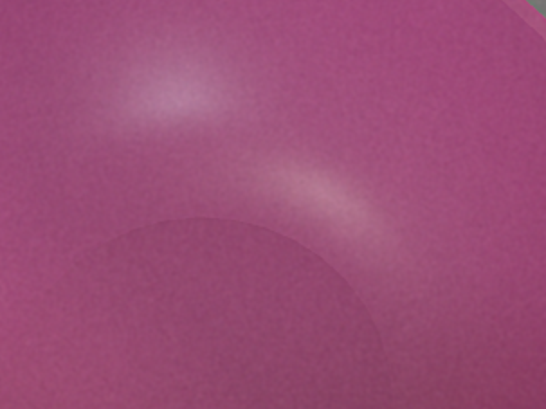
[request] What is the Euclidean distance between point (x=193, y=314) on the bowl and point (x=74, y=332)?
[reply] Around 22 mm
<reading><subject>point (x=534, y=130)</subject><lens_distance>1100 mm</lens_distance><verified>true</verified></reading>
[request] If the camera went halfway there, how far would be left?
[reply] 550 mm
